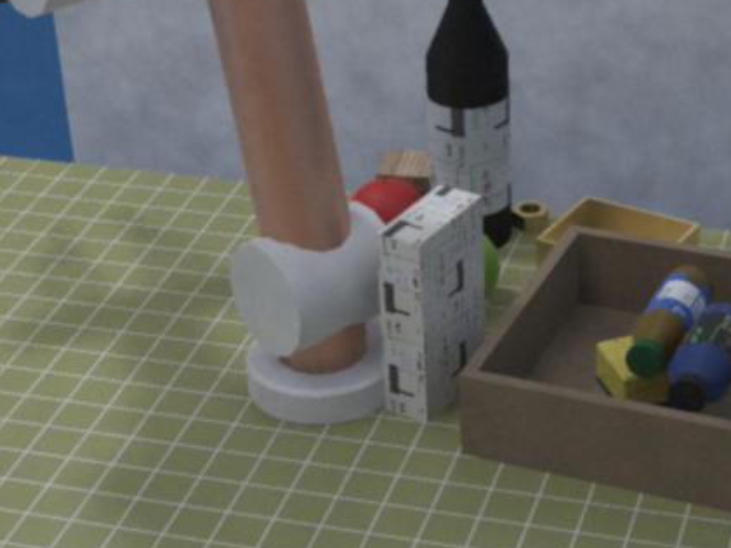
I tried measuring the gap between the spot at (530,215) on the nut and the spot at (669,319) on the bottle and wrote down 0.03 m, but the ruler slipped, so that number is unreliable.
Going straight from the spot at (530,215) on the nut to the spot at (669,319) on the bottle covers 0.33 m.
